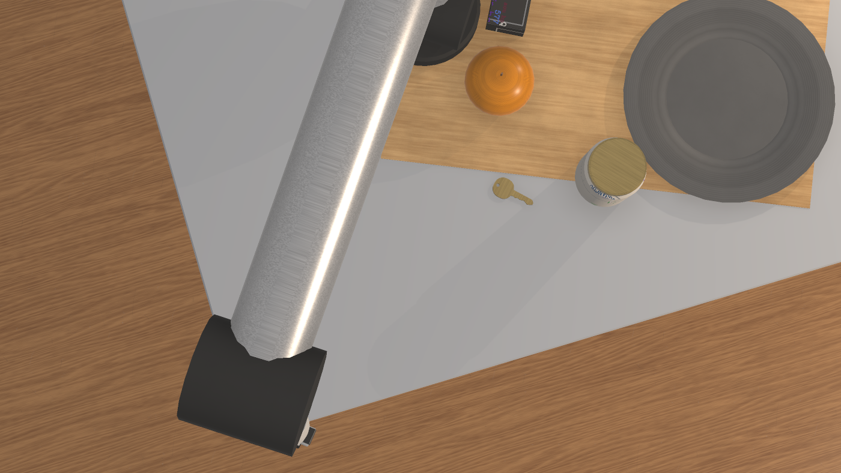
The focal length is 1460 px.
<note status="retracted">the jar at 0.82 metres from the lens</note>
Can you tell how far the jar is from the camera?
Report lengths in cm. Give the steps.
Physical span ≈ 6.9 cm
Endpoints: (589, 150), (633, 194)
Span in the image = sqrt((633 - 589)^2 + (194 - 150)^2) = 62 px
Distance from the camera = focal length * physical span / span in the image = 1460 * 6.9 / 62 = 162.5 cm
